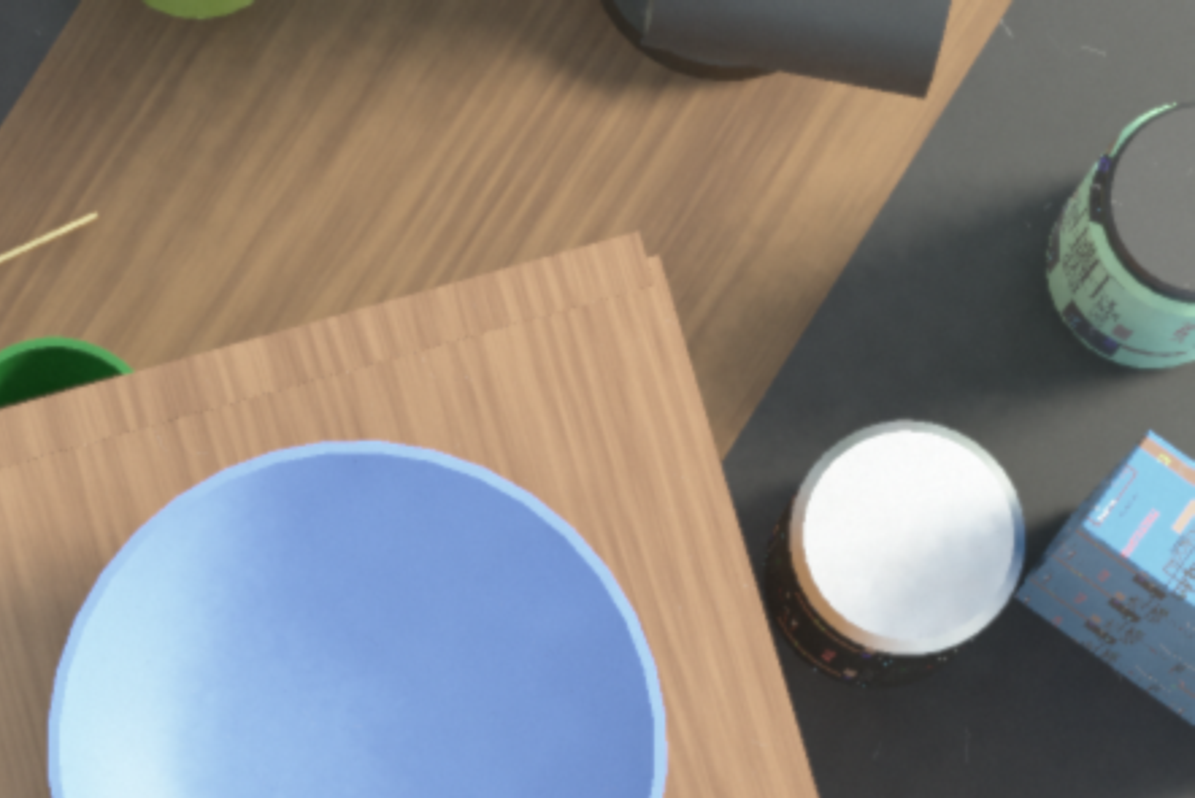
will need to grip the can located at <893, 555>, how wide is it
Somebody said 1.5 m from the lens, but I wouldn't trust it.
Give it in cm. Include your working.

Distance from the camera ≈ 263.8 cm
Opposite edges: (810, 472), (974, 637)
Span in the image = √((974 − 810)² + (637 − 472)²) = 233 px
Focal length ≈ 8390 px
Actual span = distance from the camera × span in the image ÷ focal length = 263.8 × 233 ÷ 8390 = 7.3 cm
